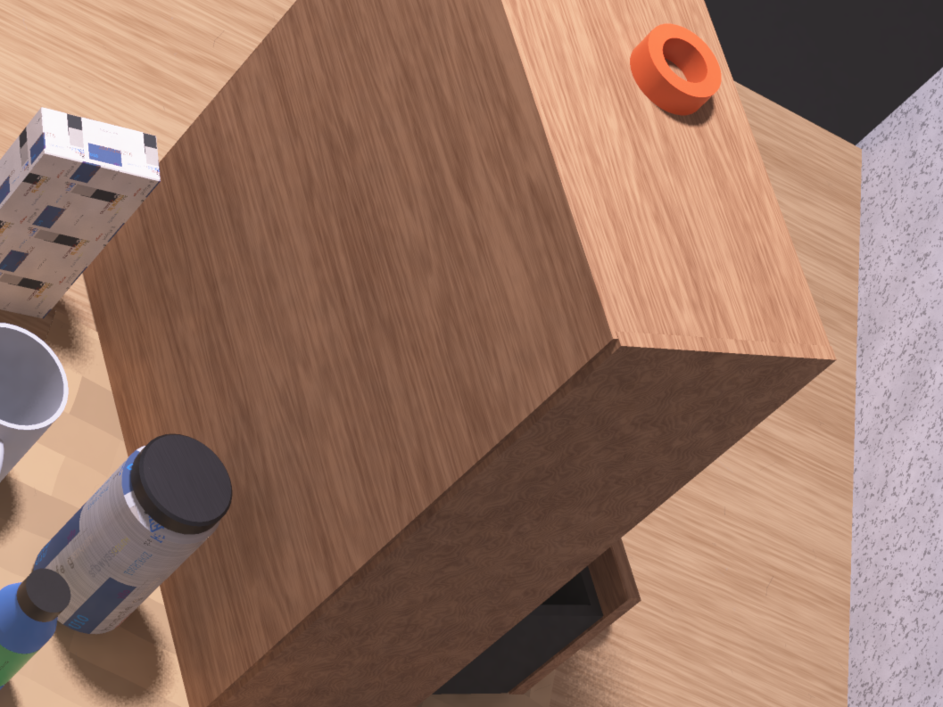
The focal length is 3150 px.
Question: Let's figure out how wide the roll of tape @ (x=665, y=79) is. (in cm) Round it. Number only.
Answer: 5

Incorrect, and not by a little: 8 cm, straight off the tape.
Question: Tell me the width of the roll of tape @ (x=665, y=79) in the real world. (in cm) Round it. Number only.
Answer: 8

